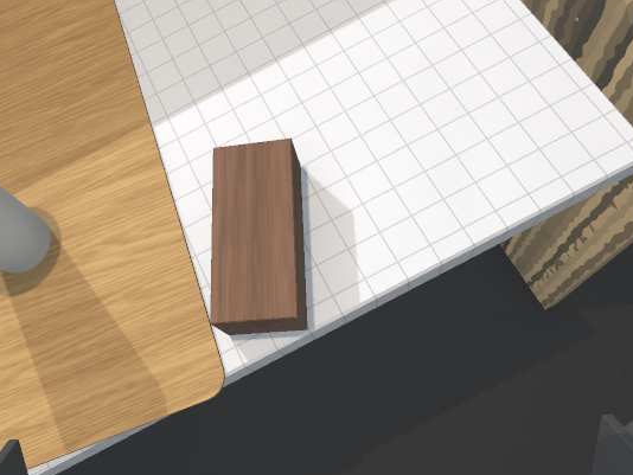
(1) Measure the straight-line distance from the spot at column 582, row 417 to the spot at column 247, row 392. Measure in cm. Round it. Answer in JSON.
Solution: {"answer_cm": 56}
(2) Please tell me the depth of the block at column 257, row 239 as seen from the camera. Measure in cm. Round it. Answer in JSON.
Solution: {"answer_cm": 32}
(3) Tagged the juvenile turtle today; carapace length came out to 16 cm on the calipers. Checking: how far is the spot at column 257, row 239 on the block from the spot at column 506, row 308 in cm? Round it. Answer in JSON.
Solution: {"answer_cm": 72}
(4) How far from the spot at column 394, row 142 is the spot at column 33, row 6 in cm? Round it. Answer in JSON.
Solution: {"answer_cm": 35}
